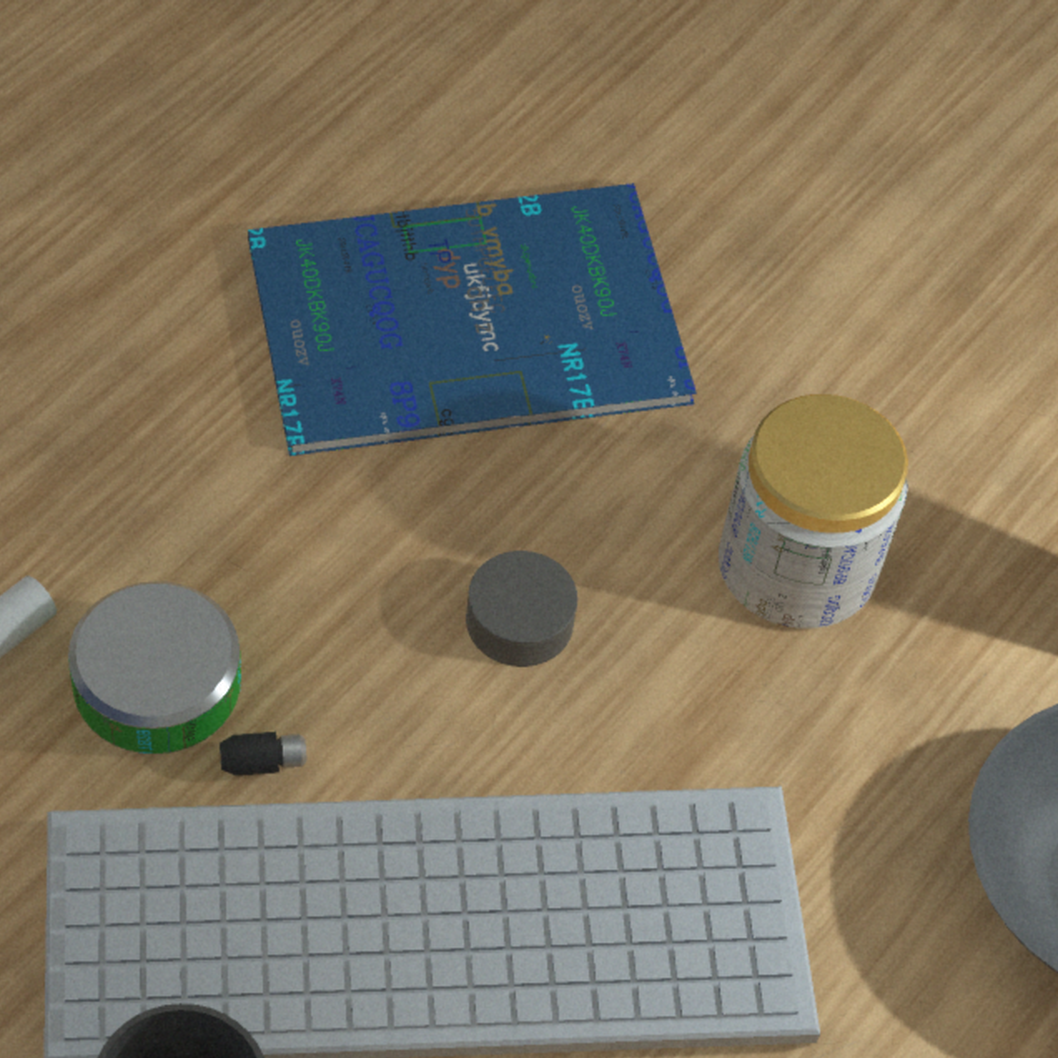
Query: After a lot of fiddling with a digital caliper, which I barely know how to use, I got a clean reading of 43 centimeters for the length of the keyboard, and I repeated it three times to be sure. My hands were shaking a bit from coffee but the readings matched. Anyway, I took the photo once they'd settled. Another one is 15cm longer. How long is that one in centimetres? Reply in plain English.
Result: It works out to 58cm.
